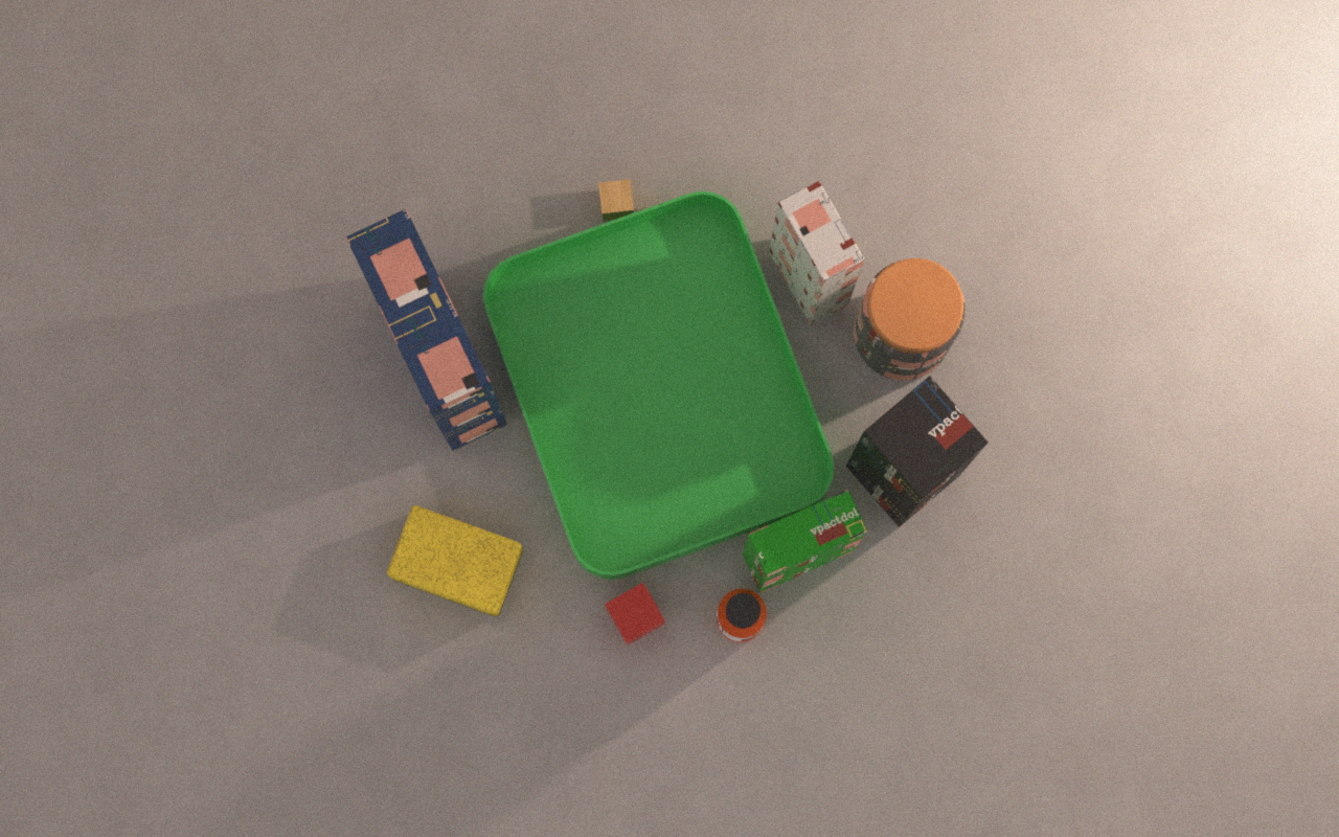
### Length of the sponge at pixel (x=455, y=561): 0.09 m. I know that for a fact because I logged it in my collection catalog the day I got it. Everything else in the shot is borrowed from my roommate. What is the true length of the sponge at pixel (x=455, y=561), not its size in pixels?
0.09 m

